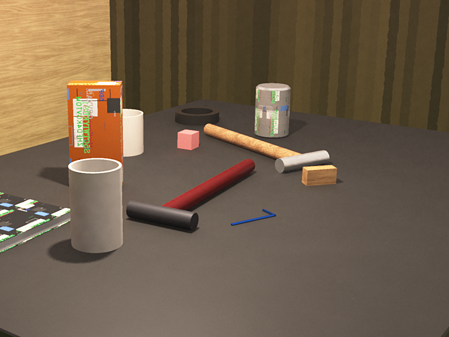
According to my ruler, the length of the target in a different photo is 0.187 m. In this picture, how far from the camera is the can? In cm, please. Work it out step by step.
True size ~ 11.7 cm
Endpoints: (271, 138), (273, 83)
Size in the image = sqrt((273 - 271)**2 + (138 - 83)**2) = 55 px
Focal length ~ 730 px
Depth = focal length * true size / size in the image = 730 * 11.7 / 55 = 155.3 cm
